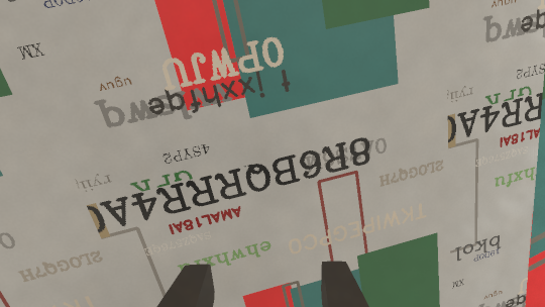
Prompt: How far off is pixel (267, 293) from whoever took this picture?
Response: Roughly 14 cm from the viewpoint.

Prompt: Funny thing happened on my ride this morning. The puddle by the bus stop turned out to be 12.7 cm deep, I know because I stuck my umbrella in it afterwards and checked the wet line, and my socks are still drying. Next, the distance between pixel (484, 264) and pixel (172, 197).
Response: The distance is about 12.9 cm.

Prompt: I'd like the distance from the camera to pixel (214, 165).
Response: Approximately 12 cm.

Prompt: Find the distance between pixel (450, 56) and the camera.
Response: It's 12 cm away.

